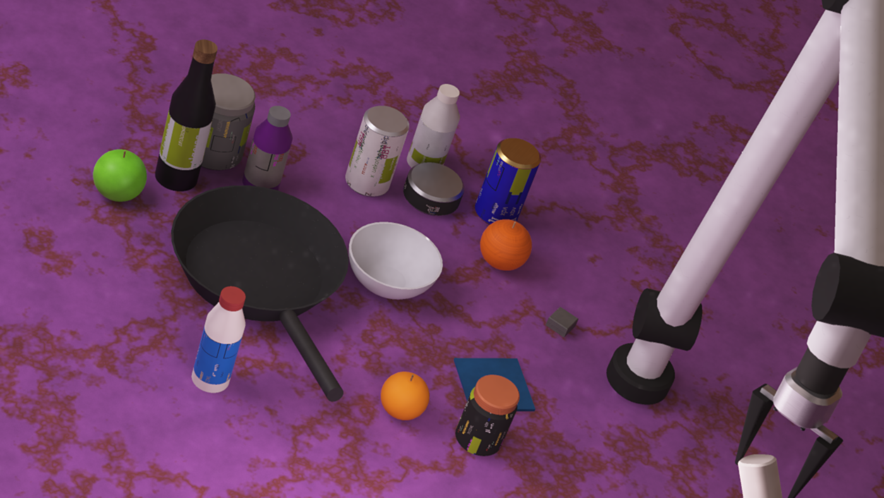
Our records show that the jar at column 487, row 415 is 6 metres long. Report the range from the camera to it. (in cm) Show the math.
6 metres can't be right, so I'll go by the picture.
Physical size ≈ 10.6 cm
Opposite edges: (472, 453), (503, 377)
Size in the image = √((503 − 472)² + (453 − 377)²) = 82 px
Focal length ≈ 1870 px
Depth = focal length × physical size / size in the image = 1870 × 10.6 / 82 = 241.7 cm
